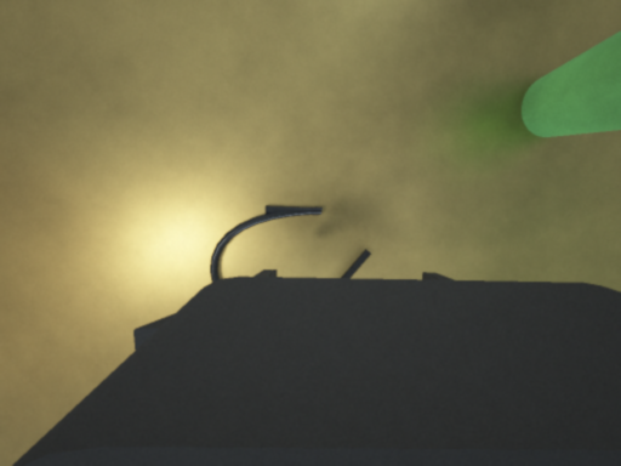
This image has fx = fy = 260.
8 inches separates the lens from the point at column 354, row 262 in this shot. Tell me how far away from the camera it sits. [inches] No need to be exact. 8 inches.
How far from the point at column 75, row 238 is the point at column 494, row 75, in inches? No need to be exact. 13 inches.
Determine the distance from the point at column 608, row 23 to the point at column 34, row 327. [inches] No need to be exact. 19 inches.
